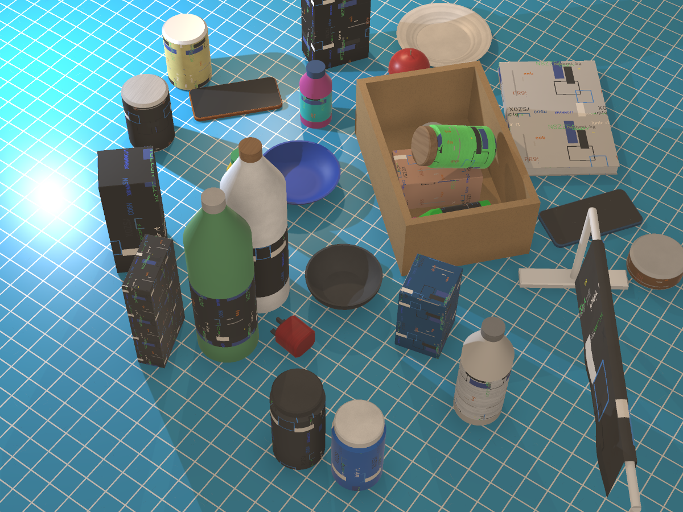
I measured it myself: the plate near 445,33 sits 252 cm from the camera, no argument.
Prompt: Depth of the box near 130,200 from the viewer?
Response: approx. 199 cm

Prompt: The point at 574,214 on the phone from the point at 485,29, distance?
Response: approx. 50 cm

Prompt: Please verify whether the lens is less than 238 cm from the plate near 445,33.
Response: no

